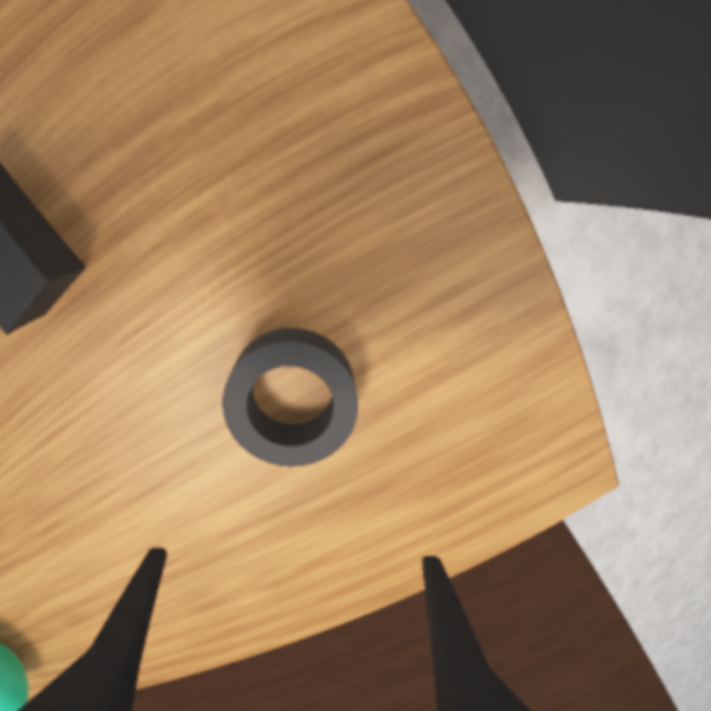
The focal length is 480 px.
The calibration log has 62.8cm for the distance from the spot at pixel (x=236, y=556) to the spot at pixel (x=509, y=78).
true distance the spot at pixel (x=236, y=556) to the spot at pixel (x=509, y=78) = 62.8cm
